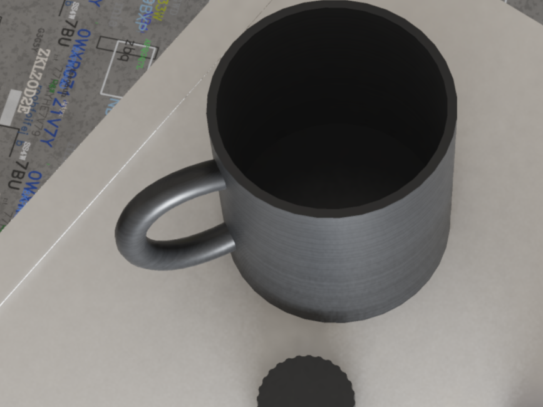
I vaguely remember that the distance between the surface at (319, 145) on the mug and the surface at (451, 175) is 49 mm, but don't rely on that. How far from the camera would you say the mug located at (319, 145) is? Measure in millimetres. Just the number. 676
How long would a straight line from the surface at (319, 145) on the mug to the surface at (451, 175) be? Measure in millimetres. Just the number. 71
